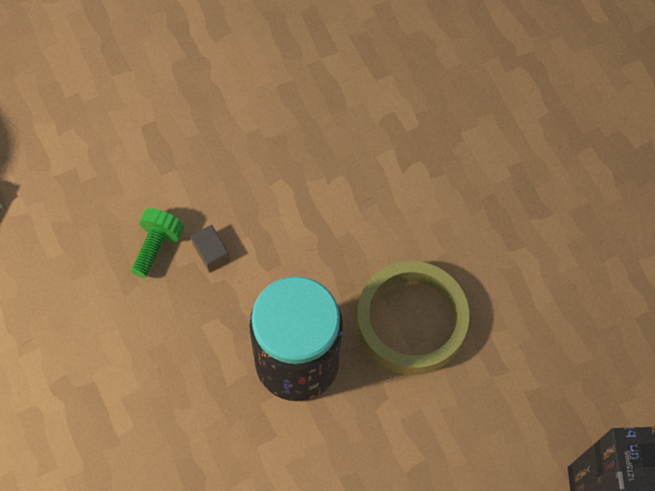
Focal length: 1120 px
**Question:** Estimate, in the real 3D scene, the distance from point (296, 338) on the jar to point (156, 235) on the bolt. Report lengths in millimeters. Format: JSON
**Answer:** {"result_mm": 204}

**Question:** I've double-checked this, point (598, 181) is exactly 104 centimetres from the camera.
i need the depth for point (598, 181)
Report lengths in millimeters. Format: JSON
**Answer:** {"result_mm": 1040}

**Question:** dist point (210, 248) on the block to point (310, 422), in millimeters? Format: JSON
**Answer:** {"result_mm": 175}

